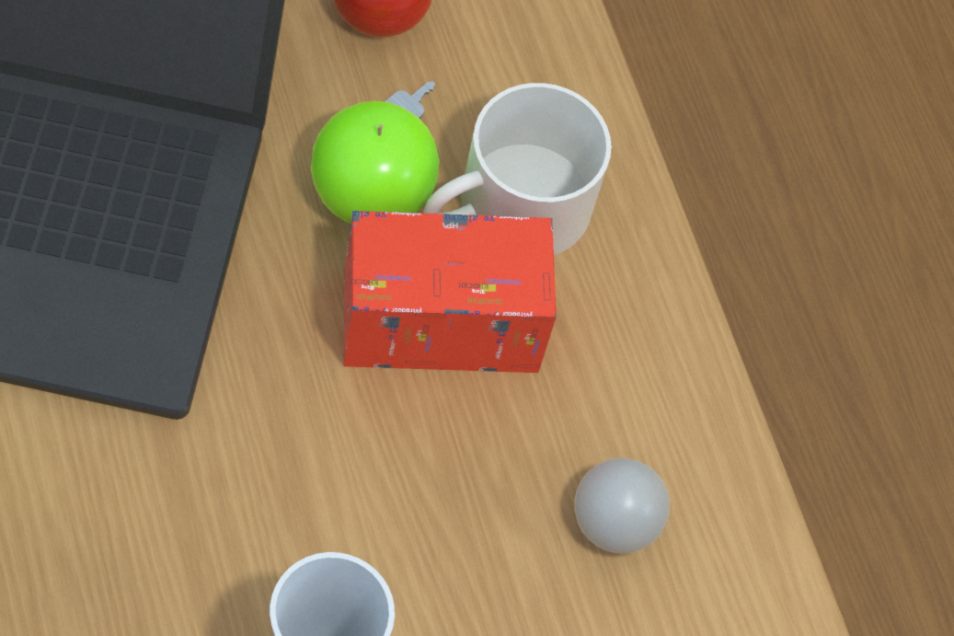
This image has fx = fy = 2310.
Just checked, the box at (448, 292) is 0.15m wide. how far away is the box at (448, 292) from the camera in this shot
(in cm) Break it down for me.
Actual size = 15.0 cm (given)
Opposite edges: (344, 288), (555, 295)
Size in the image = √((555 - 344)² + (295 - 288)²) = 211 px
Depth = focal length · actual size / size in the image = 2310 · 15.0 / 211 = 164.2 cm
